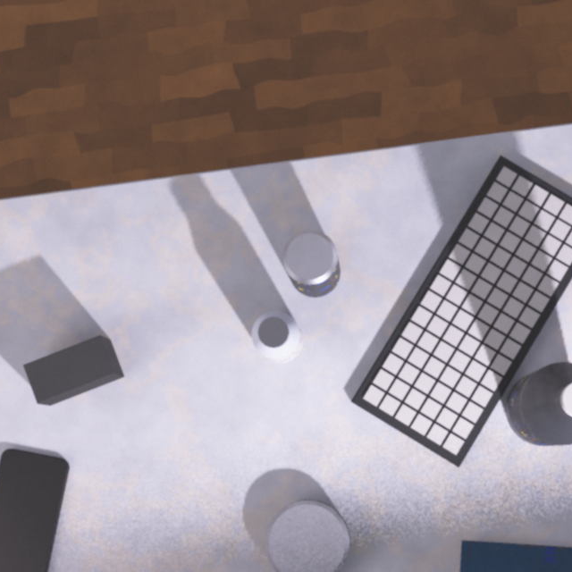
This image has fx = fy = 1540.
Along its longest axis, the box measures 0.09 m.
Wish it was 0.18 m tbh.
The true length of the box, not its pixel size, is 0.09 m.
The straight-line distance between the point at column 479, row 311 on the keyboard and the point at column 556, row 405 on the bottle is 0.26 m.
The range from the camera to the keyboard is 1.59 m.
